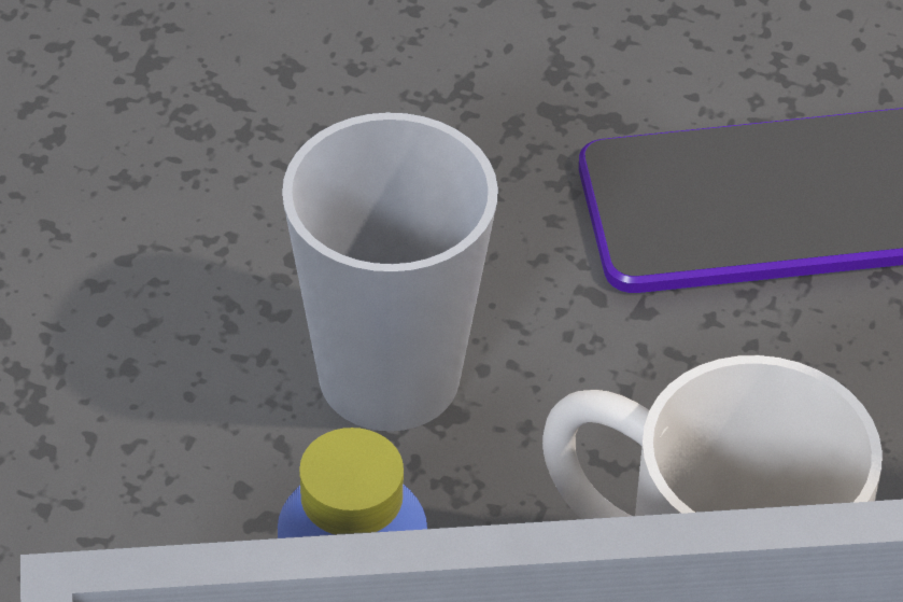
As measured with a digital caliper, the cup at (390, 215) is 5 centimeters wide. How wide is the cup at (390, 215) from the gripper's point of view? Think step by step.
Actual size ≈ 5.0 cm (from the question)
There's nothing to calculate: the width is 5.0 cm.
